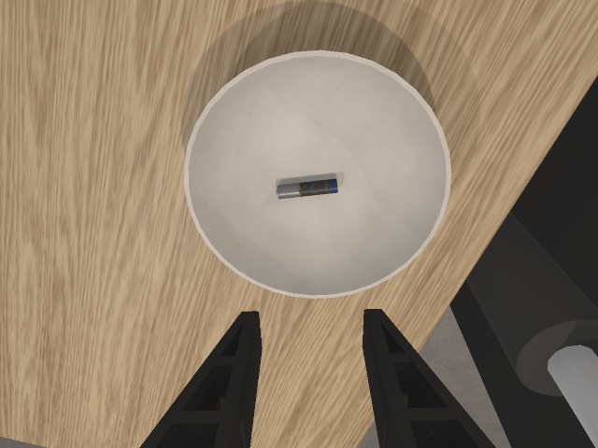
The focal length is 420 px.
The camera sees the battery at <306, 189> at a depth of 0.306 m.
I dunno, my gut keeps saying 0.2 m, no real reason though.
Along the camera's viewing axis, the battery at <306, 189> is 0.306 m out.
